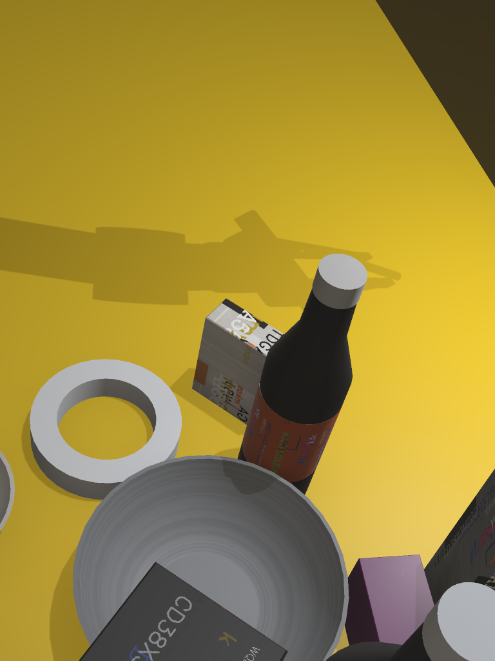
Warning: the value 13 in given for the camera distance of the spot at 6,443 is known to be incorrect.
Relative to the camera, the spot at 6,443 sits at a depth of 26.1 in.
